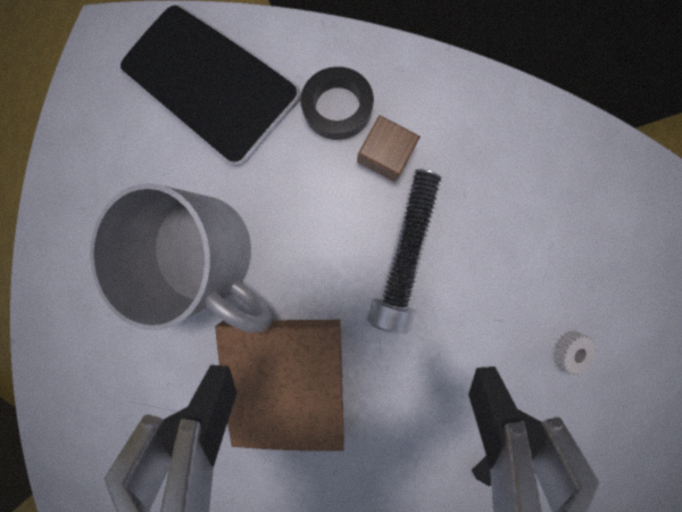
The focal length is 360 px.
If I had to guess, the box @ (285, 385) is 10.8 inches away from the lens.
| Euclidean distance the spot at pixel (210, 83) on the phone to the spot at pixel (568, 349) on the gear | 13.6 inches. |
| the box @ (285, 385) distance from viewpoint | 9.6 inches. |
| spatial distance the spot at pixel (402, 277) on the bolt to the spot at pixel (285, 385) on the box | 4.4 inches. |
